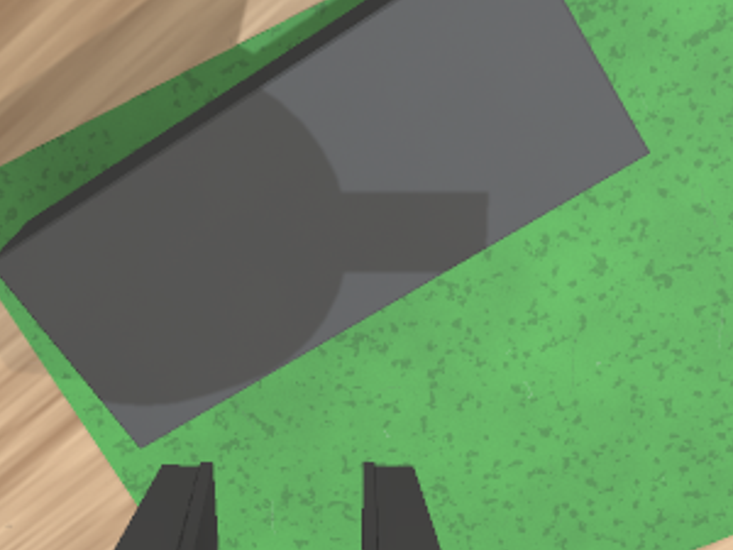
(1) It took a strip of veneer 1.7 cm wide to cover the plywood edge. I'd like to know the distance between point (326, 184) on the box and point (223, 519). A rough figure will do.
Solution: Straight-line distance, point (326, 184) on the box to point (223, 519): 13 cm.
